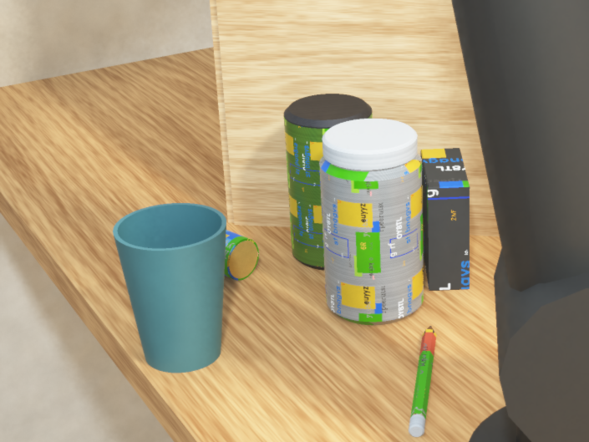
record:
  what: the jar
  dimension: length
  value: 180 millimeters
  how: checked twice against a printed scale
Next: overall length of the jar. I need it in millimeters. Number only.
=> 180
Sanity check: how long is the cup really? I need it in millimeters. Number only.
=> 143
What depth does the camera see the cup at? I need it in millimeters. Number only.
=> 1086
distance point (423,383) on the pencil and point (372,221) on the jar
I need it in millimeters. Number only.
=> 151
